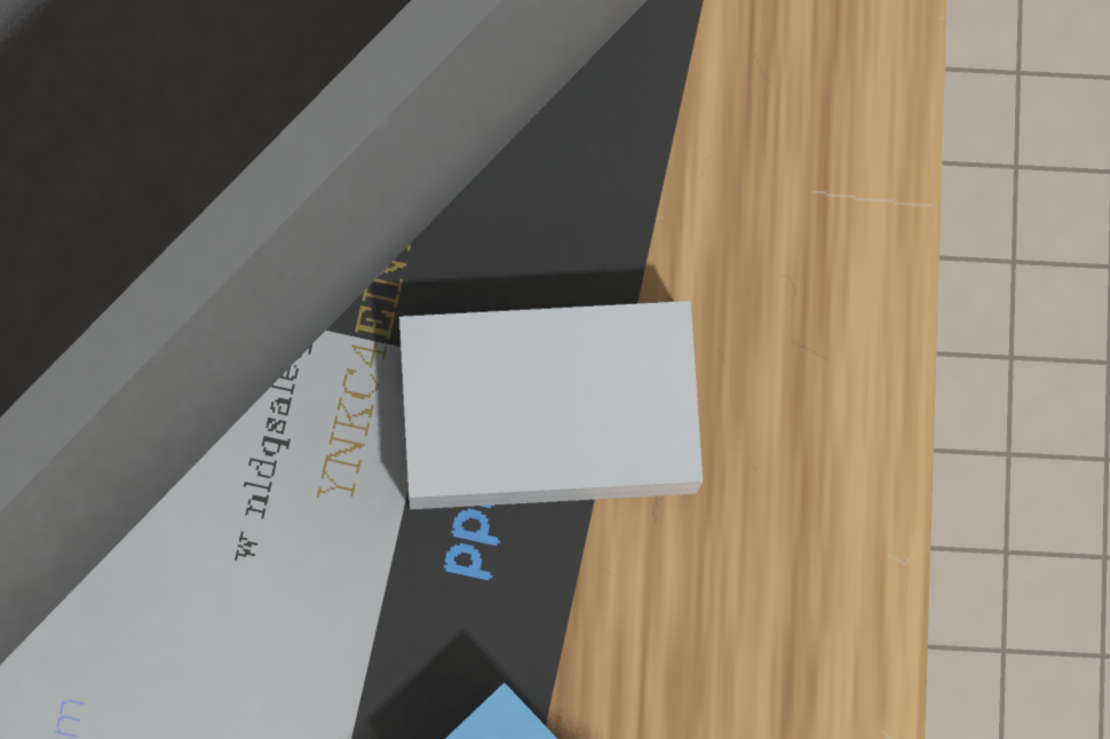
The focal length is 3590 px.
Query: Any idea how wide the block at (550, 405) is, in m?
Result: It measures about 0.036 meters.
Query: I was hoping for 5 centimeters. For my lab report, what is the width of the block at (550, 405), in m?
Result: I'd say 0.036 meters.
